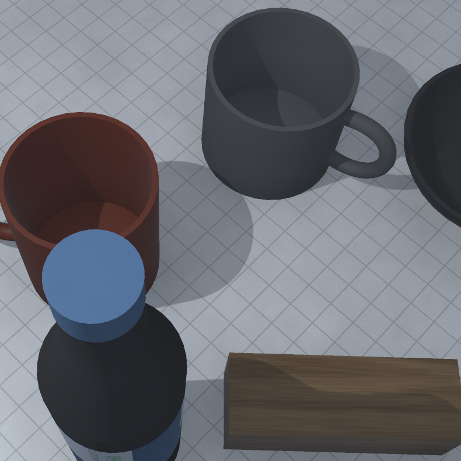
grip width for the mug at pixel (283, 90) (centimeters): 9.4
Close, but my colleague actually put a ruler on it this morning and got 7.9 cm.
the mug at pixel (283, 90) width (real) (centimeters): 7.9
